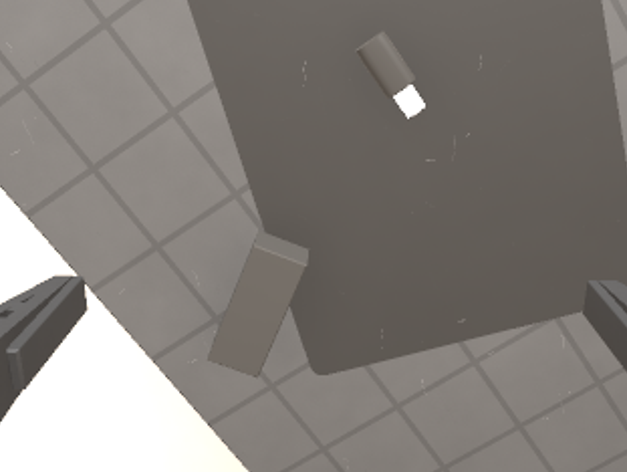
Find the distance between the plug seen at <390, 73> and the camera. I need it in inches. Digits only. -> 12.4
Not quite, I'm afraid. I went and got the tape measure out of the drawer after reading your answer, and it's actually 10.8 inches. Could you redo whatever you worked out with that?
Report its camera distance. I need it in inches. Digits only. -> 10.8
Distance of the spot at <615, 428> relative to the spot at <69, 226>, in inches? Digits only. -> 12.5
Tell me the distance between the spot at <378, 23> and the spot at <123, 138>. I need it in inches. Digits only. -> 5.3
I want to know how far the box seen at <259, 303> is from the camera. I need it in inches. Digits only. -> 12.2
